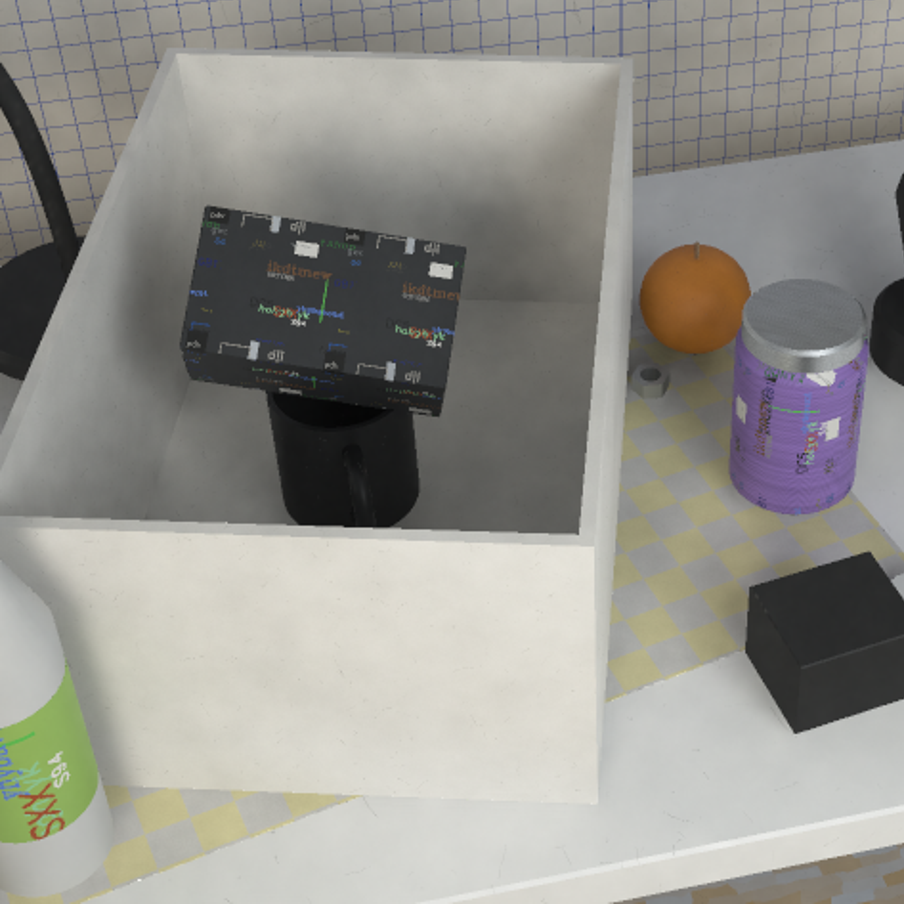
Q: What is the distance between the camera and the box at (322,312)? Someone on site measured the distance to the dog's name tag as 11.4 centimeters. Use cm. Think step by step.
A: Actual size ≈ 8.7 cm
Edge pixels: (308, 396), (335, 226)
Size in pixels = √((335 − 308)² + (396 − 226)²) = 172 px
Focal length ≈ 1910 px
Depth = focal length × actual size ÷ size in pixels = 1910 × 8.7 ÷ 172 = 96.6 cm
